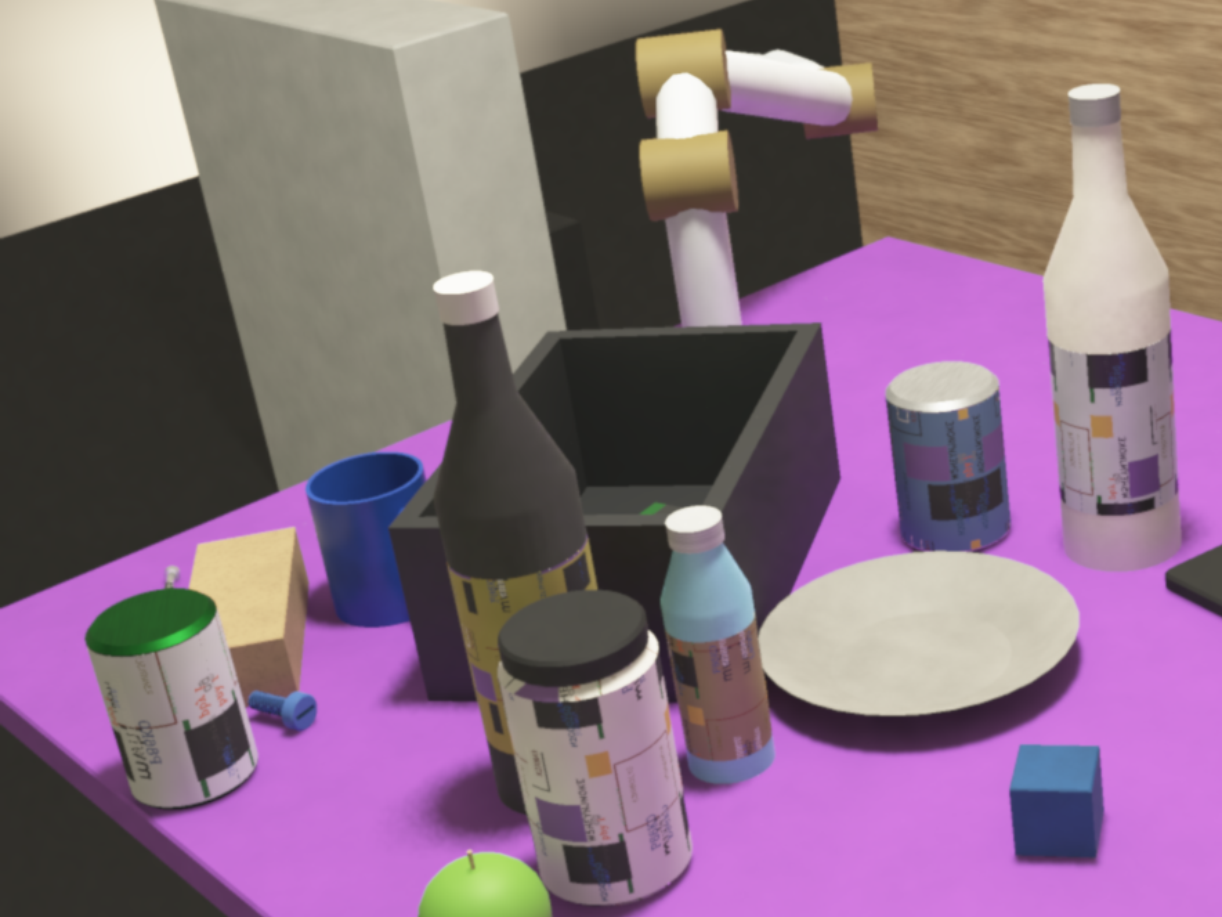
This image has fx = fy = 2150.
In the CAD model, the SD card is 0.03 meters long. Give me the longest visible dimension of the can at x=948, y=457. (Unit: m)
Probably 0.12 m.
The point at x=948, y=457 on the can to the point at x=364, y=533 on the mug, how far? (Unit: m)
Roughly 0.38 m.
